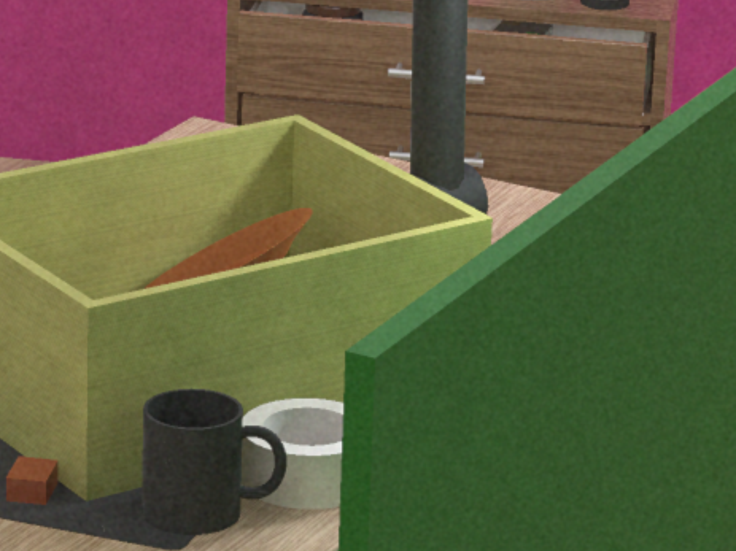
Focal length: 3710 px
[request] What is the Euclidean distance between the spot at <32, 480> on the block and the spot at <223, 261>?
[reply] approximately 0.39 m
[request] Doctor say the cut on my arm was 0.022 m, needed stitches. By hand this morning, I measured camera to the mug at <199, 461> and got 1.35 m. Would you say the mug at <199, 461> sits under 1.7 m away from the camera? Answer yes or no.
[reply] yes
